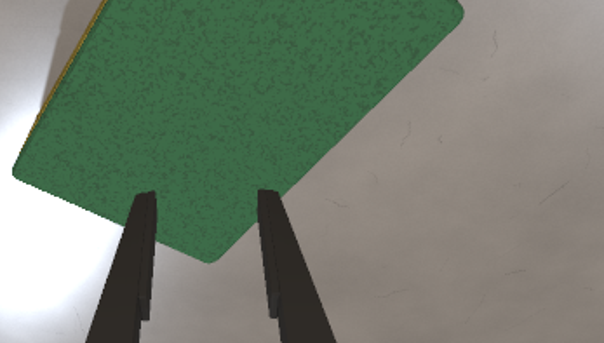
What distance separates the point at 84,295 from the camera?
Approx. 0.242 m
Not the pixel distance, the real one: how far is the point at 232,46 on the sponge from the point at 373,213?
Approx. 0.109 m
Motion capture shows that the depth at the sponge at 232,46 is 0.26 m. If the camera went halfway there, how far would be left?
0.13 m
